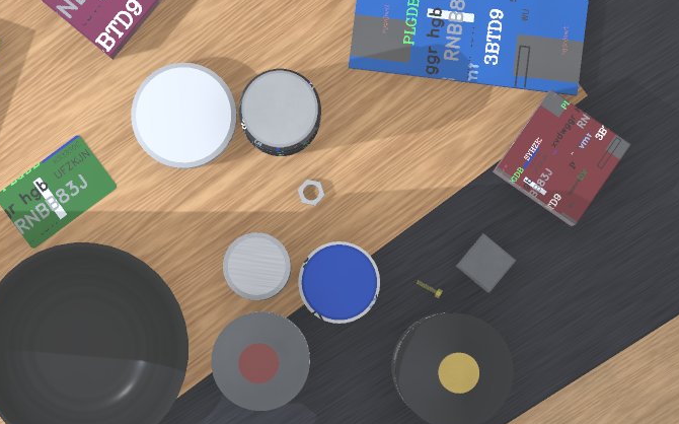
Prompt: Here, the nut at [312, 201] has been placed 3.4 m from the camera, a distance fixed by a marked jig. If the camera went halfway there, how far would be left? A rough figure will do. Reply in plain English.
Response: It works out to 1.7 m.

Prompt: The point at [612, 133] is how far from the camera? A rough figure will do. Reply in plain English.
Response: It's 3.4 m away.

